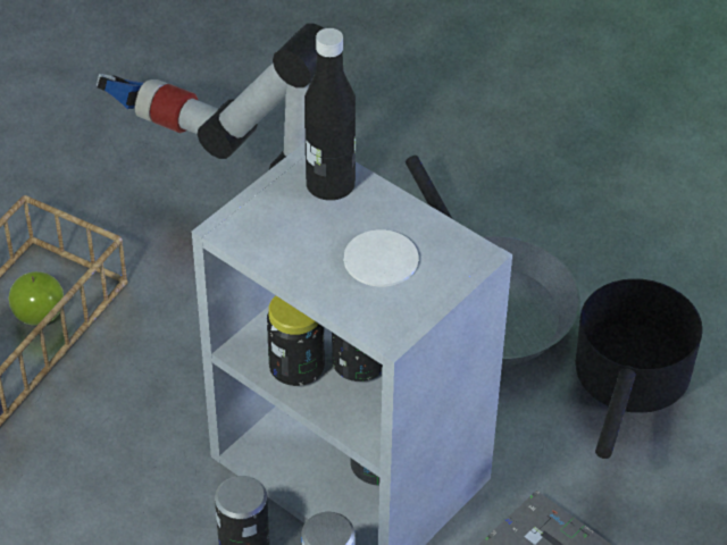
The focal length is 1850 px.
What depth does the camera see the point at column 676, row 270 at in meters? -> about 2.77 meters
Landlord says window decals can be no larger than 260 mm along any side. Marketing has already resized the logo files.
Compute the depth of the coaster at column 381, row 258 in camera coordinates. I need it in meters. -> about 2.17 meters
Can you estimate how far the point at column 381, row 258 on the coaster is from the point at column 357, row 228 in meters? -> about 0.06 meters
